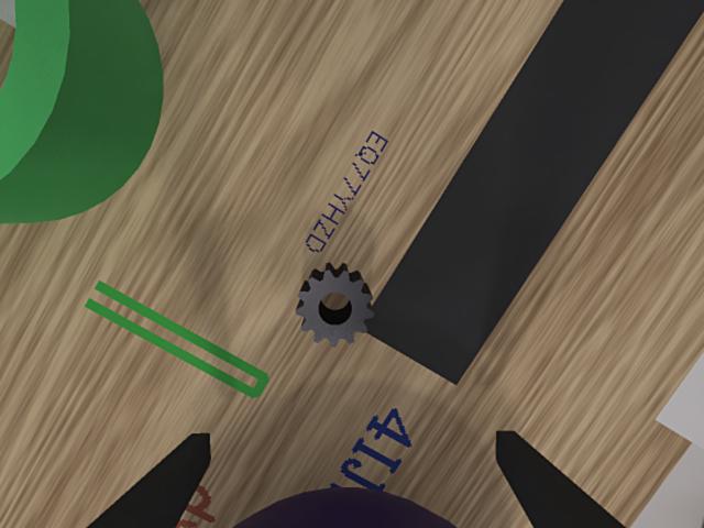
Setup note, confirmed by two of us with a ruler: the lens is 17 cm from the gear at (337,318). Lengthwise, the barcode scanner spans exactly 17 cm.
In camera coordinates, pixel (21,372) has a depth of 18 cm.
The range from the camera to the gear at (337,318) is 17 cm.
